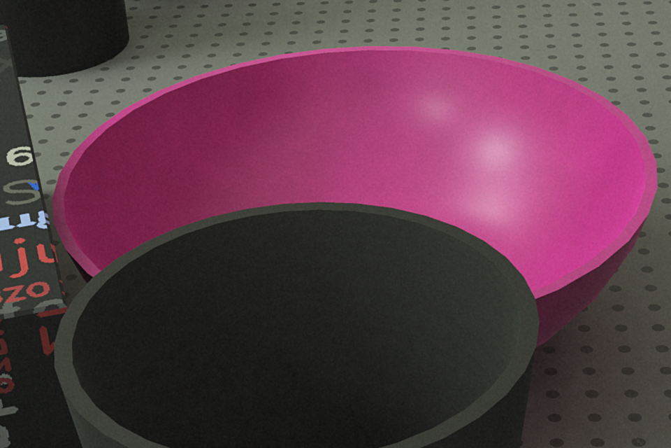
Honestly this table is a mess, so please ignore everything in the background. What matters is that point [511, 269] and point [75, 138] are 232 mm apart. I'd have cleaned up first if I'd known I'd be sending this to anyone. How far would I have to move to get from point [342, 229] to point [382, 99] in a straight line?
I get 146 mm.
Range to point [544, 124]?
Depth: 354 mm.
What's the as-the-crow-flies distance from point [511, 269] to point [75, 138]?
I get 232 mm.
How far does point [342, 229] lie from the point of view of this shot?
Depth: 231 mm.
